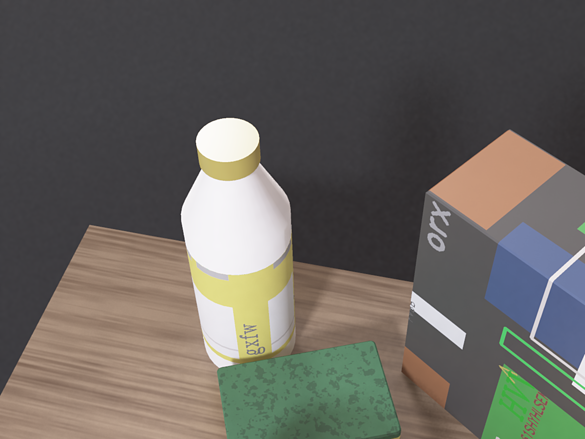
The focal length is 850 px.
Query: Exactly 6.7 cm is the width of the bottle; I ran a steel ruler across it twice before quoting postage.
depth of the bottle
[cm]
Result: 51.9
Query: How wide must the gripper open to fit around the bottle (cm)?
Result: 6.7
